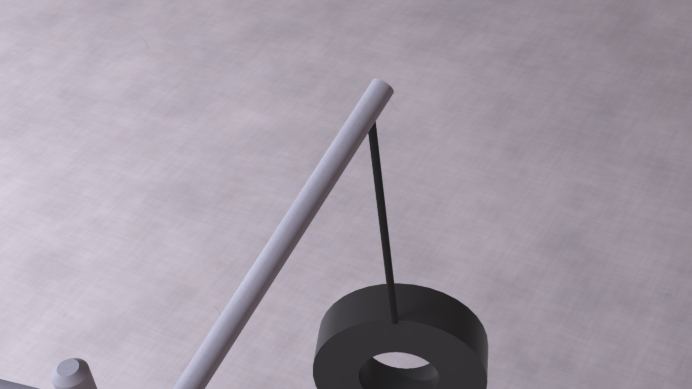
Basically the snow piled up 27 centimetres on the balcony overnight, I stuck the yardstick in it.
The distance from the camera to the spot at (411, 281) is 78.1 centimetres.
